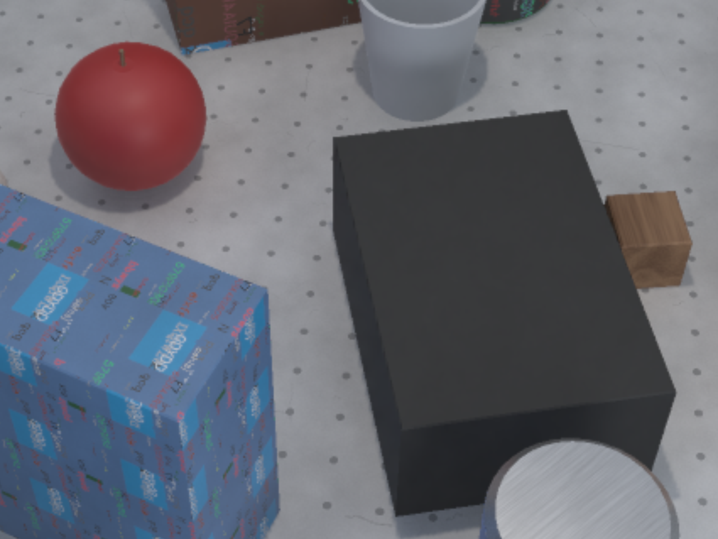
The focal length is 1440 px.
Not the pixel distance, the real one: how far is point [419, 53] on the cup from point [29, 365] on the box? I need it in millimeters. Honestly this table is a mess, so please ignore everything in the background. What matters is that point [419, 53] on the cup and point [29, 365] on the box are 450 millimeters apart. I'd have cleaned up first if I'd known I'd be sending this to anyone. 450 mm
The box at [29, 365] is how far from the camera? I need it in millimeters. 700 mm
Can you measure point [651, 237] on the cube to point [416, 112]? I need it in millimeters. 222 mm
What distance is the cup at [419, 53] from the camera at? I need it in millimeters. 1044 mm
